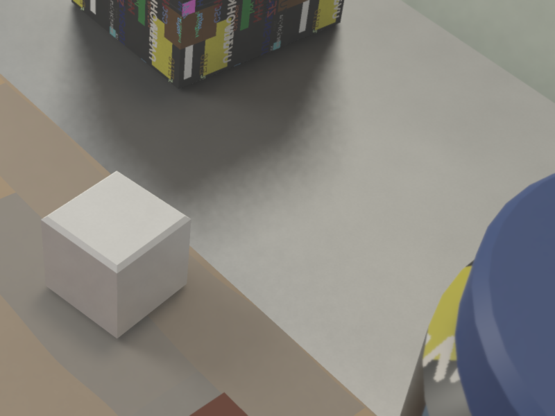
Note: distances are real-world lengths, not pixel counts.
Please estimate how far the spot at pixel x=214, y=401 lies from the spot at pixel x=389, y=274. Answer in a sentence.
The distance is about 10.7 centimeters.
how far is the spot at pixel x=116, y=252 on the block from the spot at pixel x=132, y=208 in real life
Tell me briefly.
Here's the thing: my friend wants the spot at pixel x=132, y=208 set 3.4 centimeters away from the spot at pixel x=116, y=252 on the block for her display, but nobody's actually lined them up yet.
~1.9 centimeters
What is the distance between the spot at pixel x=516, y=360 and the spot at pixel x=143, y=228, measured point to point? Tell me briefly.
~17.9 centimeters
